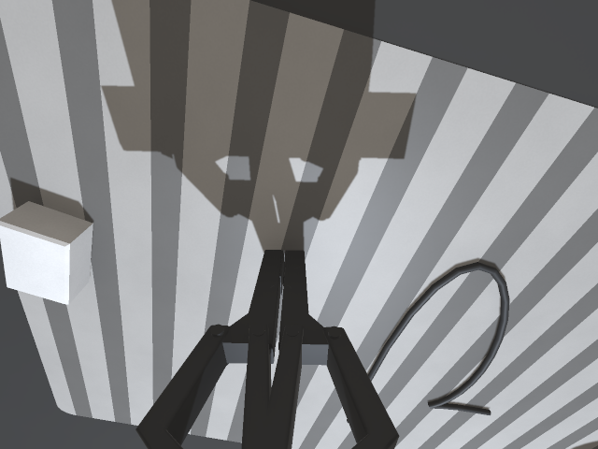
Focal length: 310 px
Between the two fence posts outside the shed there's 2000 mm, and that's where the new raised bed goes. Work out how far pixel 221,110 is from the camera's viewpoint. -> 123 mm
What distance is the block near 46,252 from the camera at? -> 141 mm
